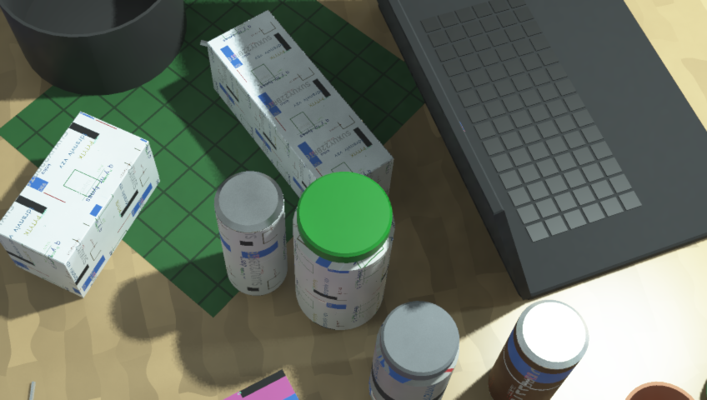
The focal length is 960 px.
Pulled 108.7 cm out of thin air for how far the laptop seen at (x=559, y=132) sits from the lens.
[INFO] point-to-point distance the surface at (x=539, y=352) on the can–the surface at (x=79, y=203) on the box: 39 cm
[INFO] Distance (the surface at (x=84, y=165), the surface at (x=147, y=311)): 13.5 cm
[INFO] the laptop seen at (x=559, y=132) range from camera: 91.2 cm
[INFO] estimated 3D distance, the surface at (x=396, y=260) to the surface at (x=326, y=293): 12.3 cm
